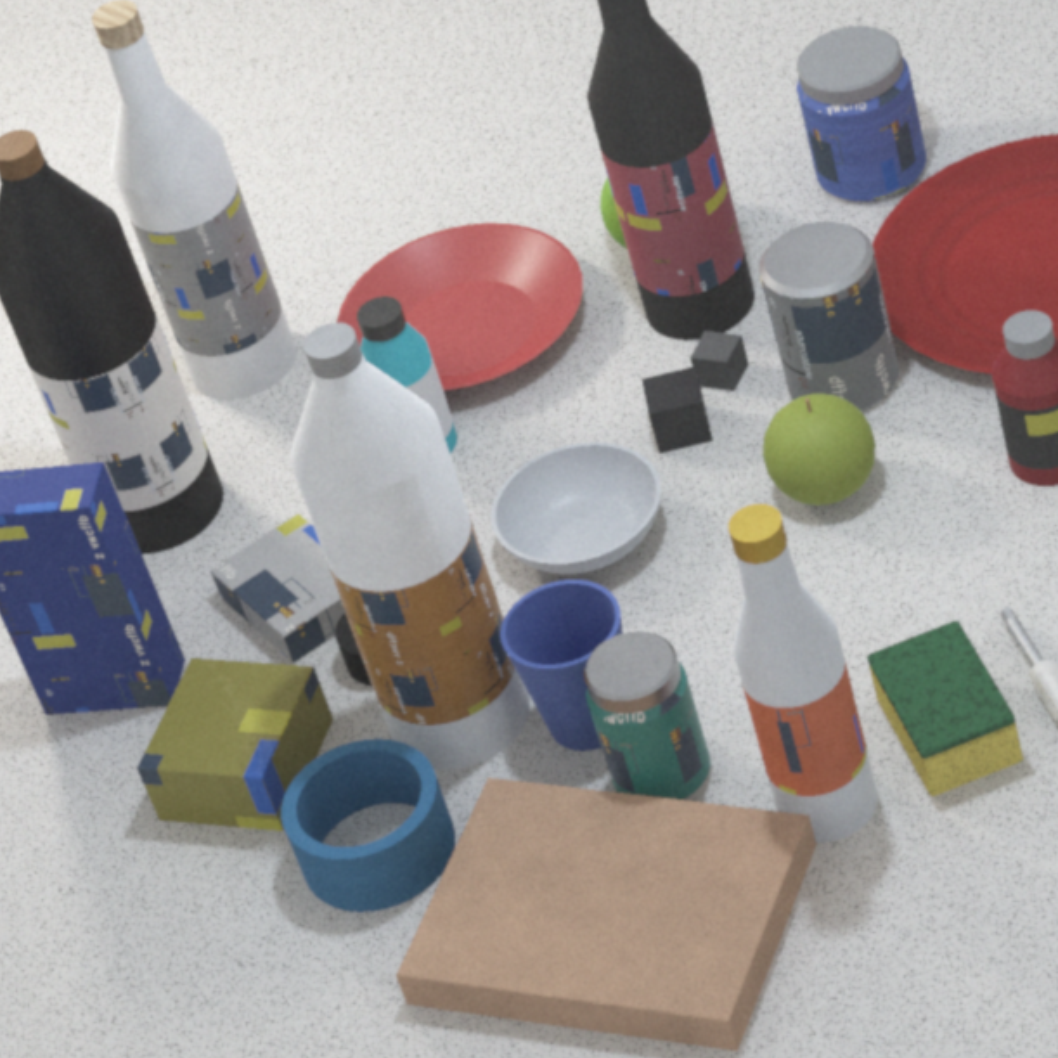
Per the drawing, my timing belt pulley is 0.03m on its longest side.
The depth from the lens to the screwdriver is 2.25m.
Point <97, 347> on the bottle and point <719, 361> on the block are 0.4m apart.
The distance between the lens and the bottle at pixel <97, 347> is 2.39m.
